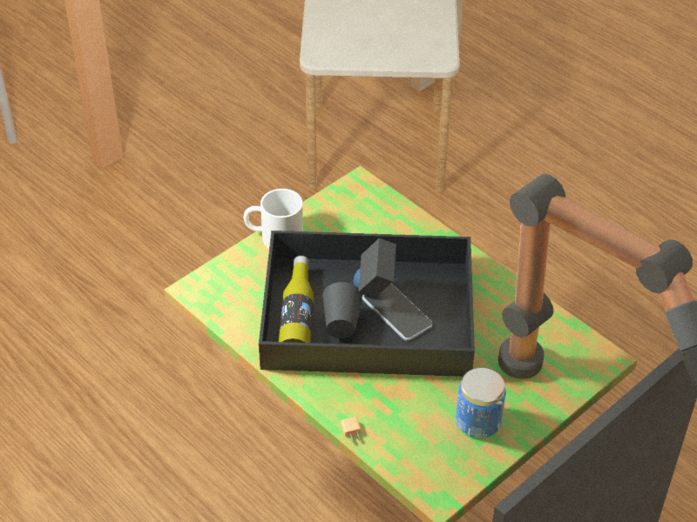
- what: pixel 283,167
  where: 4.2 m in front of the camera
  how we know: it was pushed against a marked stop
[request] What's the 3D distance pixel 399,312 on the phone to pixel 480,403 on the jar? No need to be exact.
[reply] 0.3 m
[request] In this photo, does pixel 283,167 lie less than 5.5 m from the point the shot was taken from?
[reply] yep
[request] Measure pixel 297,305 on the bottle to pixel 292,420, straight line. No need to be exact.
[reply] 0.9 m
